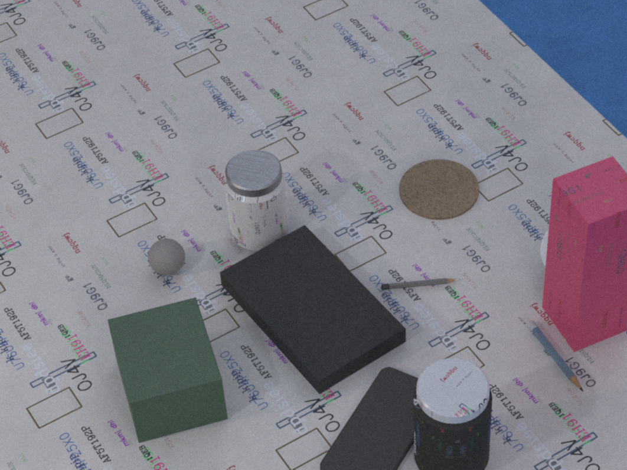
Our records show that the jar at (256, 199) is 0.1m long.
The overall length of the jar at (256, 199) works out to 0.1m.
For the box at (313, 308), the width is 0.1m.
